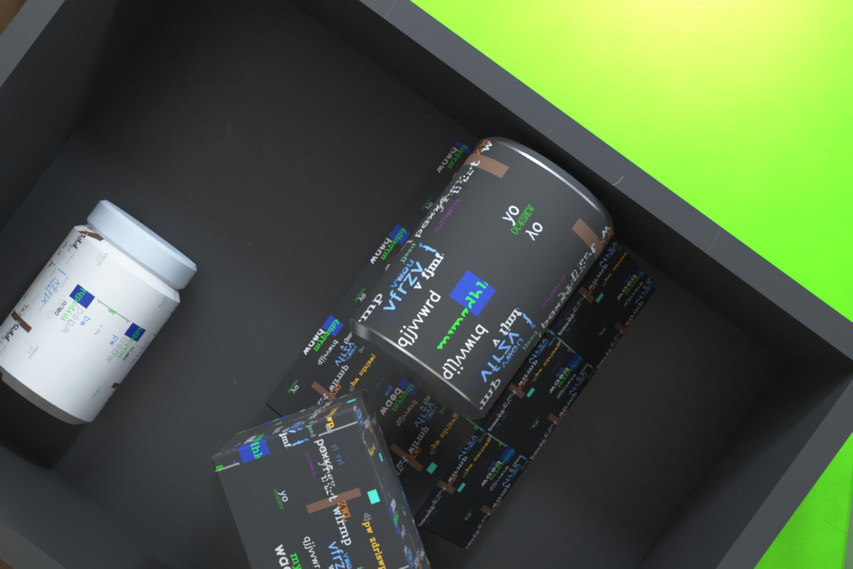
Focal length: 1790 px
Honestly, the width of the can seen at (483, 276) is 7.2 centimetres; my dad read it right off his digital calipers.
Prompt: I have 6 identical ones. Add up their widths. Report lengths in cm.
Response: 43.2 centimetres.

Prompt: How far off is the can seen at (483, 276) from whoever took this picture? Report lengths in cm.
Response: ~76.6 centimetres.

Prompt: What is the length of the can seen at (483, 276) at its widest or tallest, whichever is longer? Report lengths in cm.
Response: ~11.5 centimetres.

